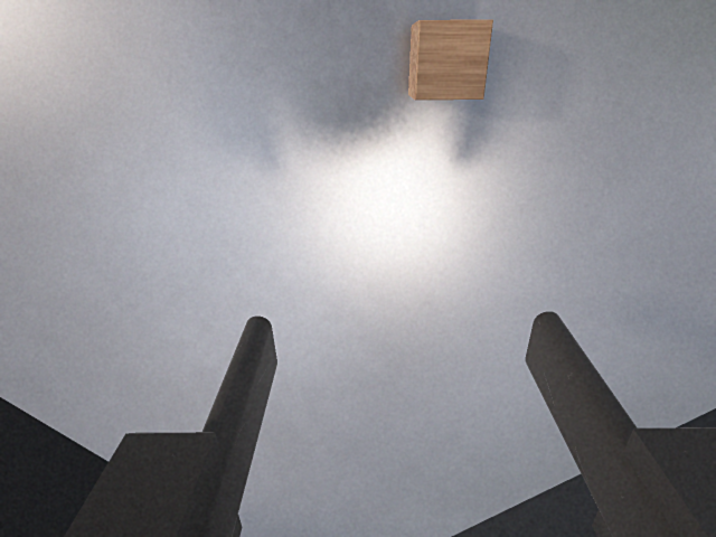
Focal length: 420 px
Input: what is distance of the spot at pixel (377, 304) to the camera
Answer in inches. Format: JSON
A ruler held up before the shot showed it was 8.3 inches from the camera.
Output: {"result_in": 8.3}
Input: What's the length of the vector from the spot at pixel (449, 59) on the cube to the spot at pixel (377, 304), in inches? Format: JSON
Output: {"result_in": 4.6}
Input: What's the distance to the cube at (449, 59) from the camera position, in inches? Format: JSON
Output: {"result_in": 5.5}
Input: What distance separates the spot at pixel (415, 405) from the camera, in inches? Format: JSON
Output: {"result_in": 9.5}
